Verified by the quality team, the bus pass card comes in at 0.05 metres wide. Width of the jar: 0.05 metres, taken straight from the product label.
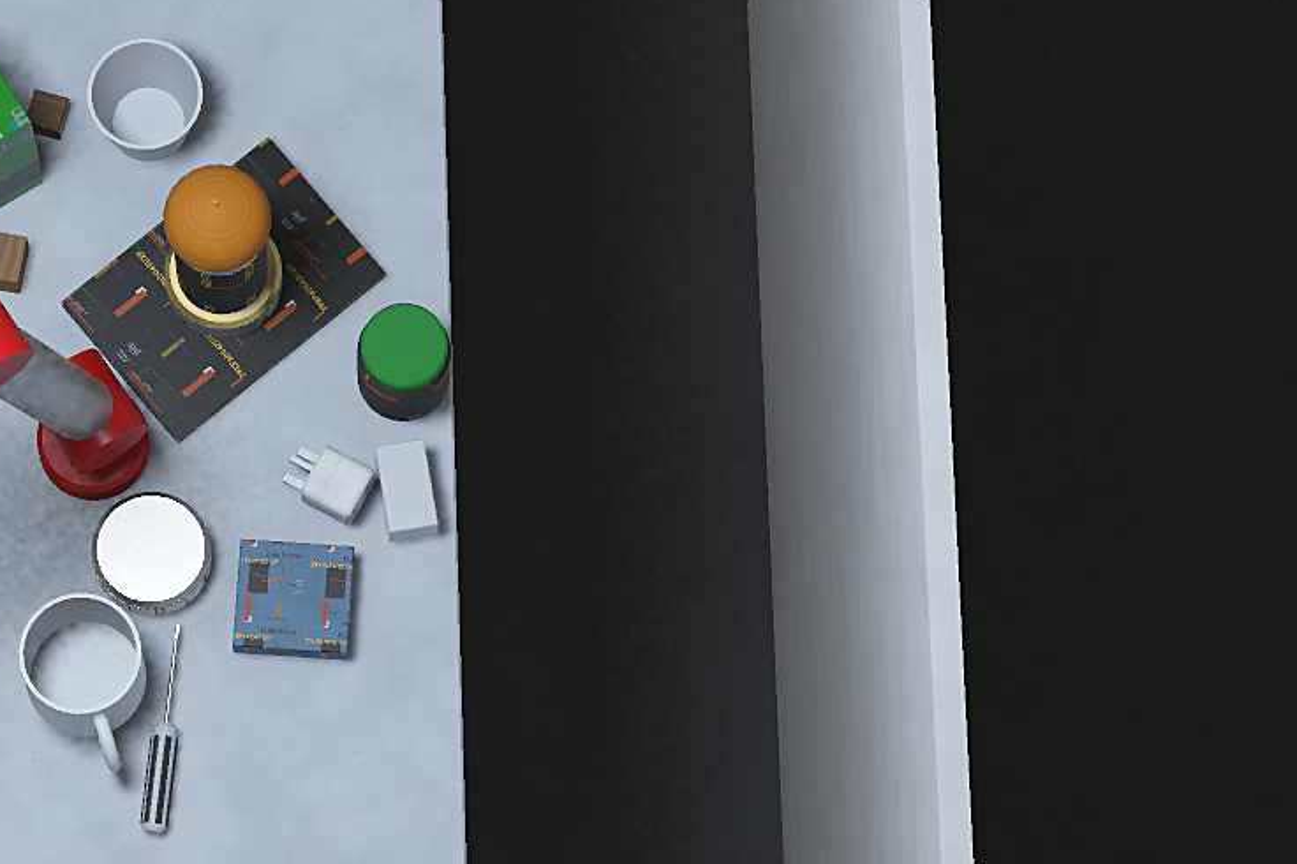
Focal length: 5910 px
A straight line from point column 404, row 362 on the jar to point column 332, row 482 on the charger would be 0.08 metres long.
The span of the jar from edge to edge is 0.05 metres.
